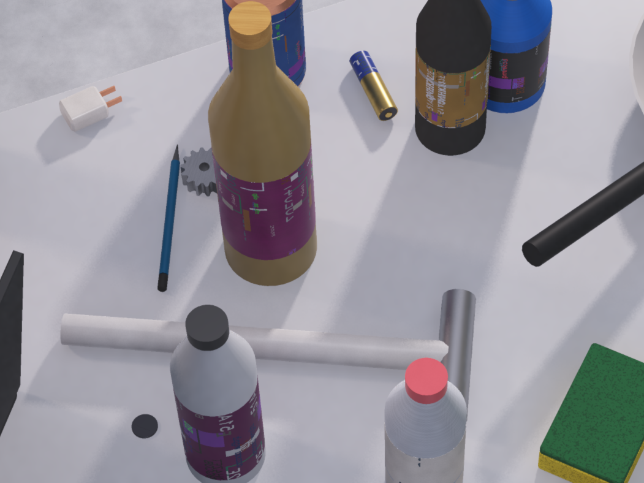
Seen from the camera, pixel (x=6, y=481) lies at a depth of 1.7 m.
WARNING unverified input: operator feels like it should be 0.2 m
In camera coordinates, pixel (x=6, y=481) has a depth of 1.7 m.
